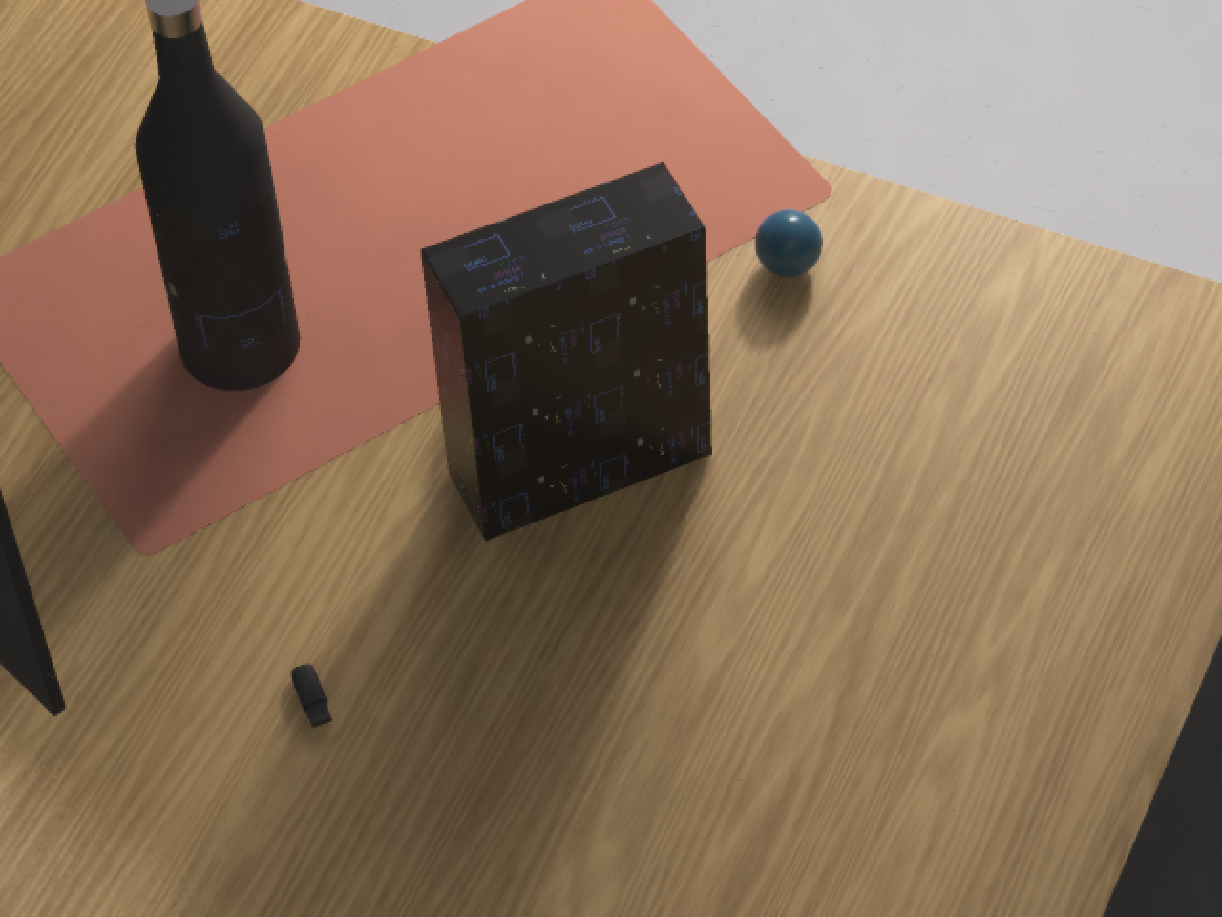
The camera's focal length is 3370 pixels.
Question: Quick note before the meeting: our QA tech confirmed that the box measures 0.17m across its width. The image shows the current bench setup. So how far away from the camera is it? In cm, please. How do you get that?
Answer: Actual span: about 17.0 cm (your figure)
Opposite edges: (440, 399), (706, 303)
Span in pixels = sqrt((706 - 440)^2 + (399 - 303)^2) = 283 px
Depth = focal length * actual span / span in pixels = 3370 * 17.0 / 283 = 202.4 cm
